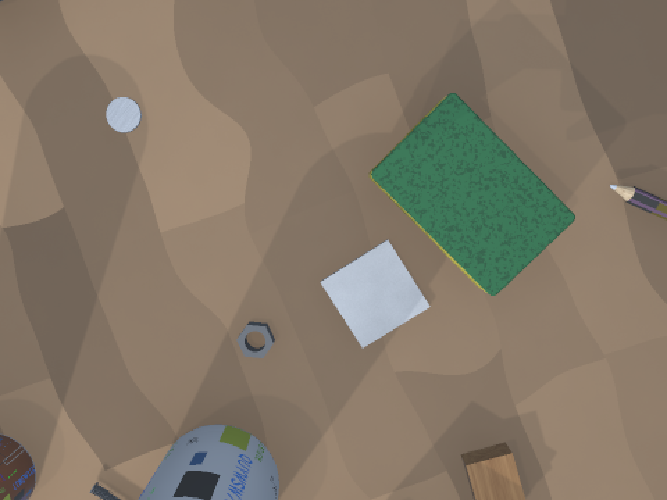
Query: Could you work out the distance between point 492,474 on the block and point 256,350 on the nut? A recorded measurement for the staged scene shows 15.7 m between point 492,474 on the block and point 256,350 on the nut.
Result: 15.7 m can't be right. It looks like about 15.7 cm.
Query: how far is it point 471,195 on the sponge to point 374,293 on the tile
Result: 8.2 cm
